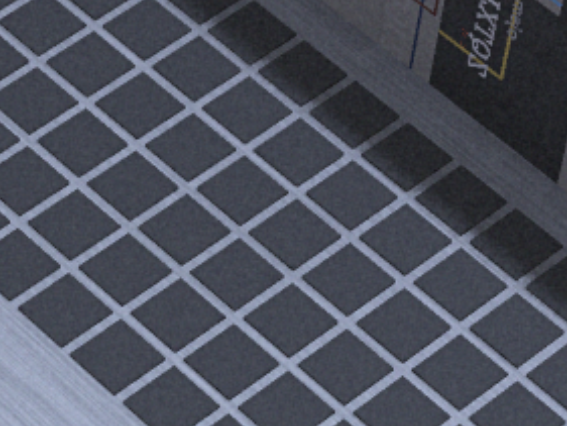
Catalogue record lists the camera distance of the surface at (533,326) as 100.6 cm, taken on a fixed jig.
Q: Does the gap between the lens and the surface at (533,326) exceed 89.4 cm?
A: yes
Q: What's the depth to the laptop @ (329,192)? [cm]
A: 103.7 cm
